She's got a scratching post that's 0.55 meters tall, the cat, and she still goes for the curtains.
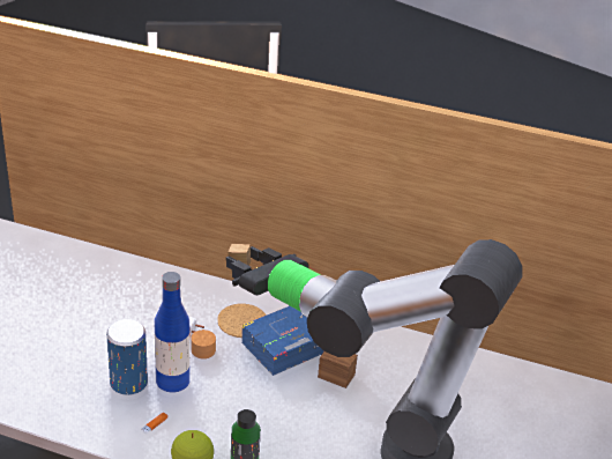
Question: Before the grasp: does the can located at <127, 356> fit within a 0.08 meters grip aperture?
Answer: Yes.

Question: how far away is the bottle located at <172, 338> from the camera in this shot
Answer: 1.71 meters.

